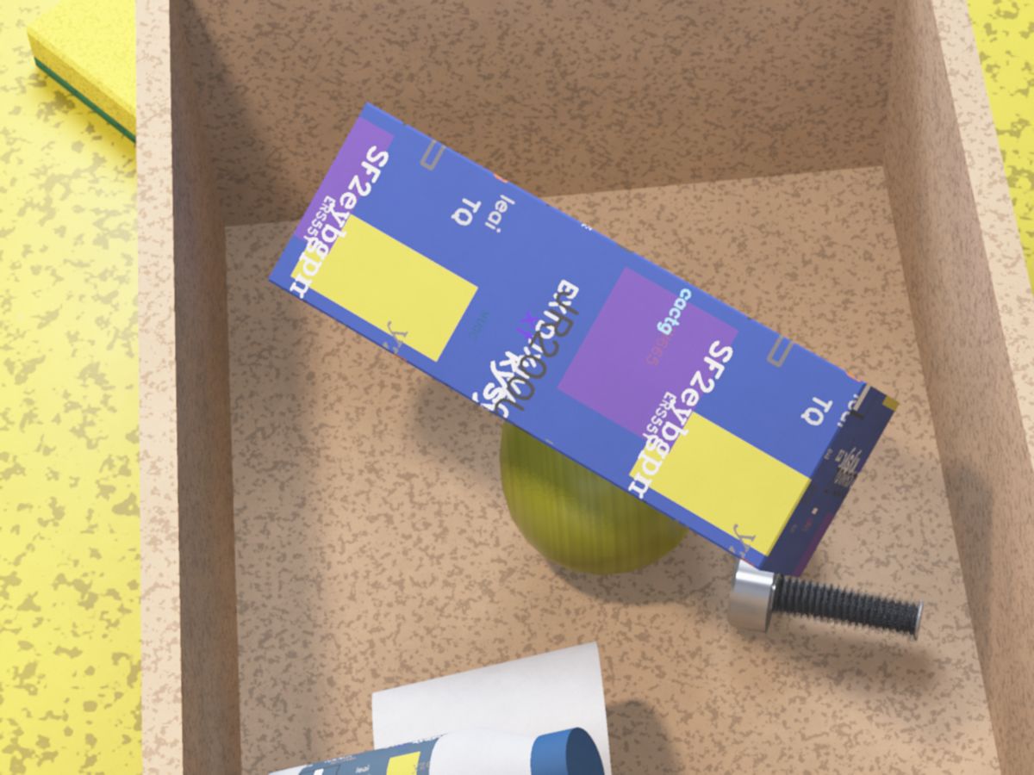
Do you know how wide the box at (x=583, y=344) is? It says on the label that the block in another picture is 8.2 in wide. 2.8 in.
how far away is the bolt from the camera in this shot 43.6 in.
